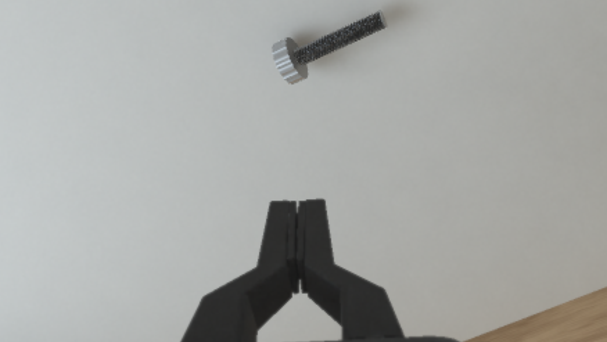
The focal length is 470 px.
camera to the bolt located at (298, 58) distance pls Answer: 7.9 inches
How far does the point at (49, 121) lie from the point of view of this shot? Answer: 9.8 inches
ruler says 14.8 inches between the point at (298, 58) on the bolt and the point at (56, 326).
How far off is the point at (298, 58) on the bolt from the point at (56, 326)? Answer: 14.8 inches
